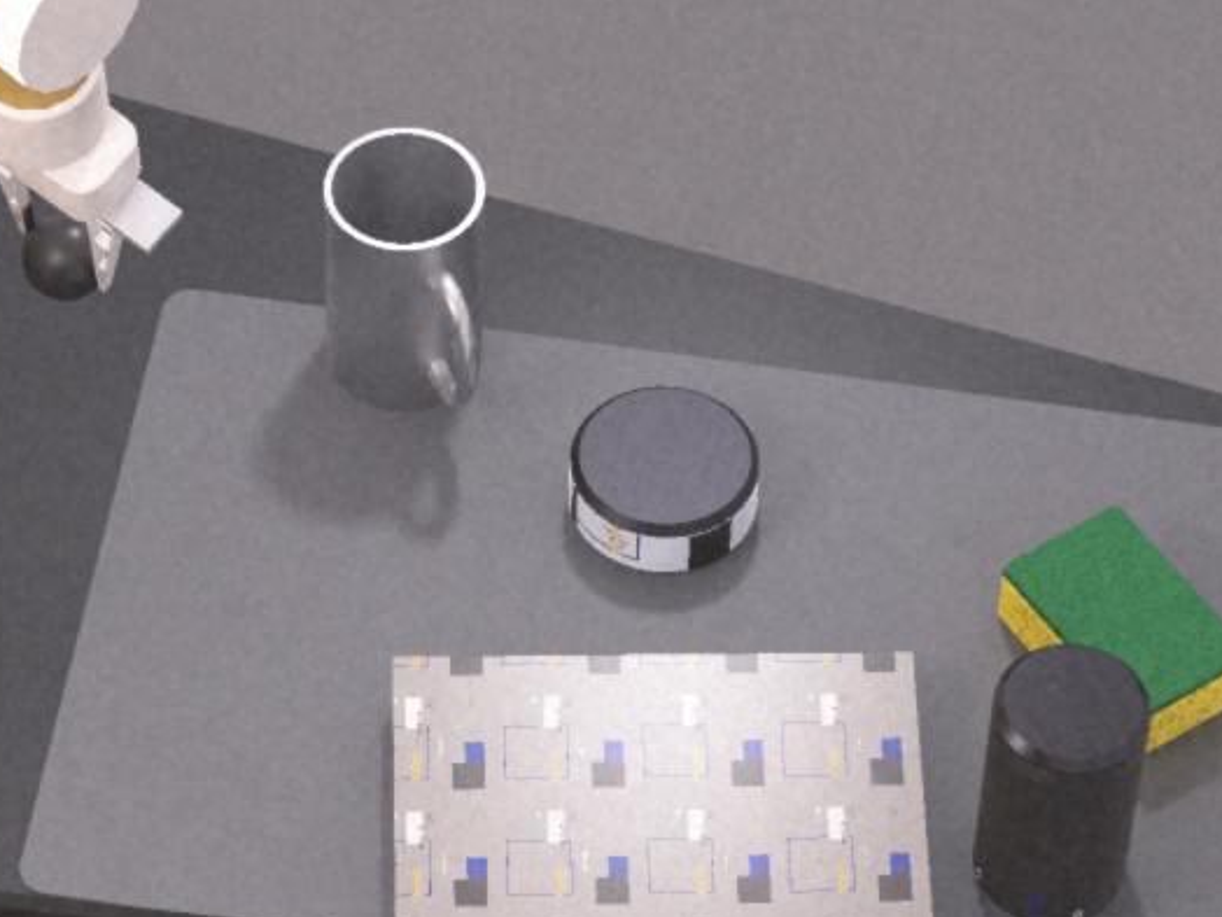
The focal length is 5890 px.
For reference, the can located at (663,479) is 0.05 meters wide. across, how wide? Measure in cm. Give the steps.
Physical size ≈ 5.0 cm, as given
So the width is 5.0 cm.
